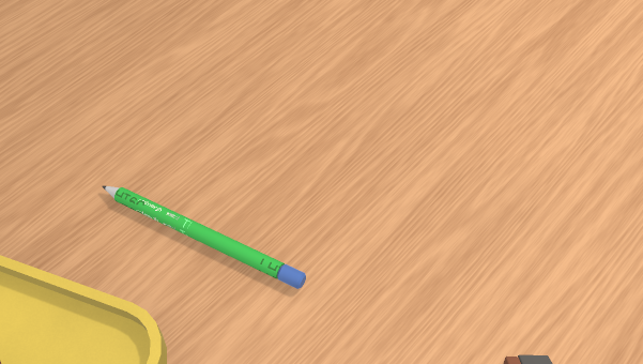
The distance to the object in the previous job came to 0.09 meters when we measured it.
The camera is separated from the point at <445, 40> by 0.367 meters.
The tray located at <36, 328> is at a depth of 0.257 meters.
